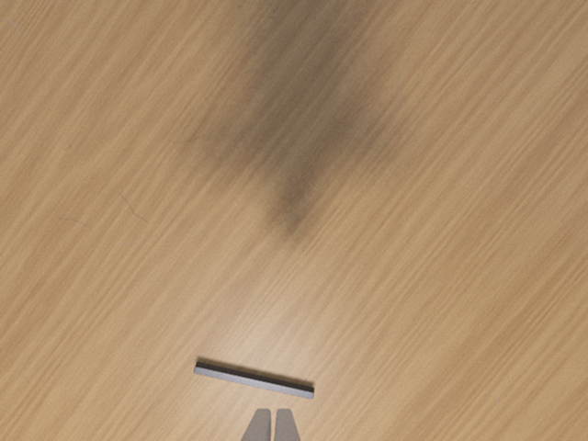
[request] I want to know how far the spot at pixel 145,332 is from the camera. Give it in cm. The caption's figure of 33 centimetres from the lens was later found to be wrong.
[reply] 26.7 cm or so.
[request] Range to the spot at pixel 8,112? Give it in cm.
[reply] Its depth is about 25 cm.
